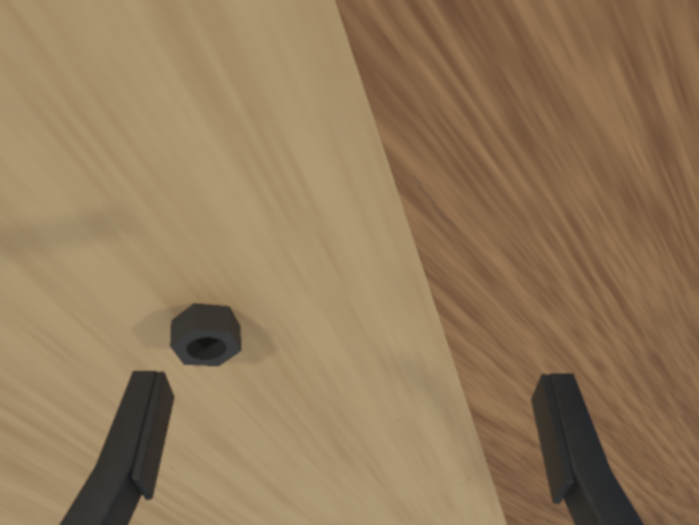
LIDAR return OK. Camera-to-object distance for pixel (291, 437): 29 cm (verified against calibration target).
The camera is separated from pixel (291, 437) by 29 cm.
